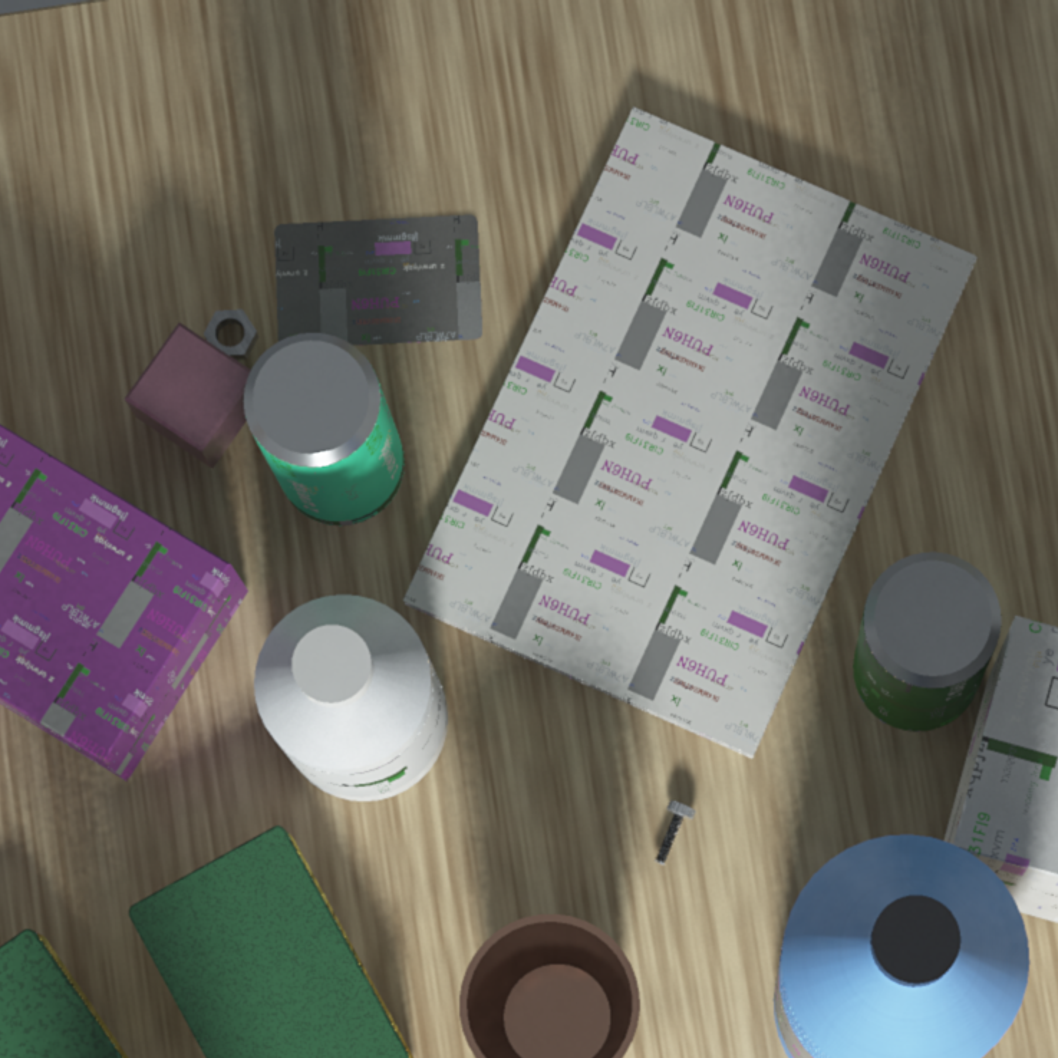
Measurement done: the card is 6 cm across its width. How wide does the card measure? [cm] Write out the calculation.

True size ≈ 6.0 cm (your figure)
Answer: 6.0 cm
